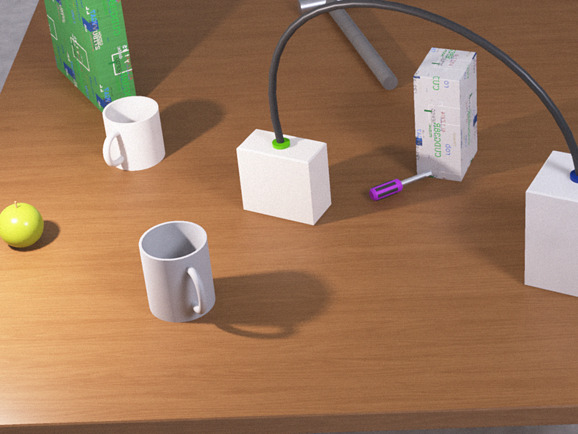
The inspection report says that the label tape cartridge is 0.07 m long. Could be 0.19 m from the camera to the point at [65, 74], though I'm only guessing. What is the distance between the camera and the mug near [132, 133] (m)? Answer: 2.1 m.
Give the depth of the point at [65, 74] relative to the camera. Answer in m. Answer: 2.39 m.
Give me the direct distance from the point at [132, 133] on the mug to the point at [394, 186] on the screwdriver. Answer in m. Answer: 0.39 m.
